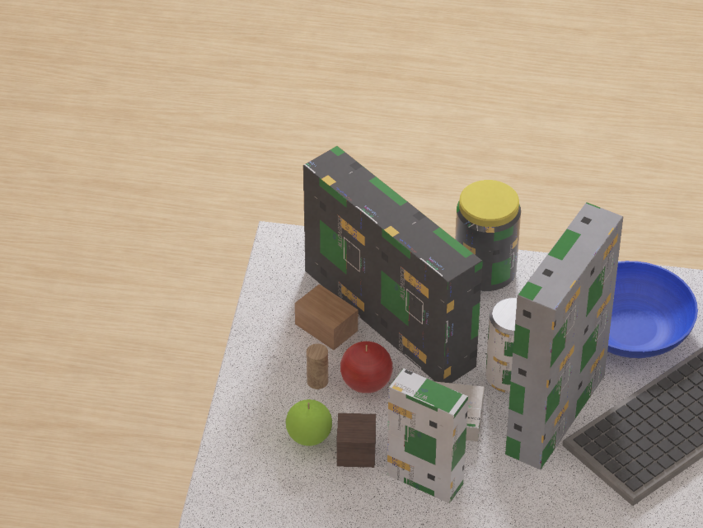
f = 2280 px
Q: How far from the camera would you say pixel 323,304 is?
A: About 10.1 feet.
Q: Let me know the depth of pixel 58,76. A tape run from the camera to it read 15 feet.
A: 15 feet.
